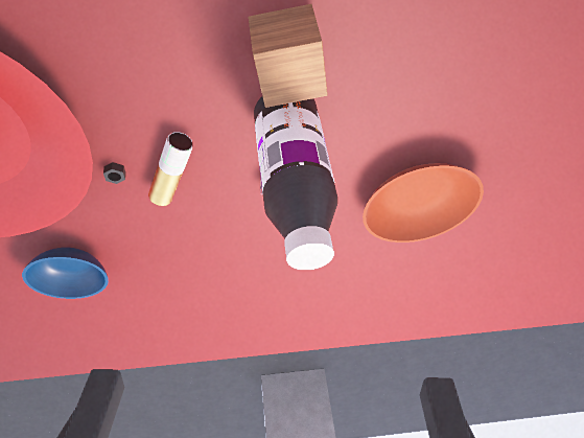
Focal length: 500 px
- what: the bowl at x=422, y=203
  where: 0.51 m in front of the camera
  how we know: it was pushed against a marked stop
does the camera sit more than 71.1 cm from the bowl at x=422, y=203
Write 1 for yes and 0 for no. 0
